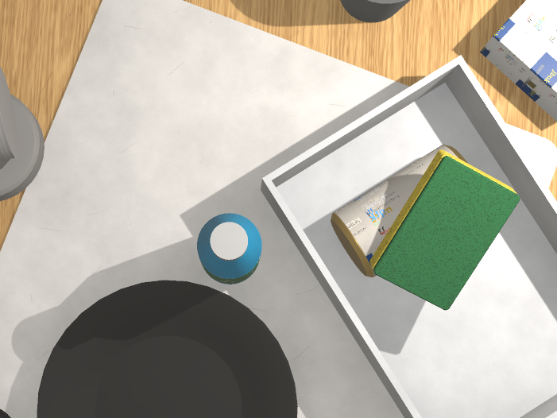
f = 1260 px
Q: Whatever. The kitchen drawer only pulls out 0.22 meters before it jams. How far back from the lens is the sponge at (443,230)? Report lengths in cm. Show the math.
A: True size ≈ 11.7 cm
Endpoints: (407, 290), (481, 171)
Apparent size = sqrt((481 - 407)^2 + (290 - 171)^2) = 140 px
Depth = focal length * true size / apparent size = 1260 * 11.7 / 140 = 105.3 cm
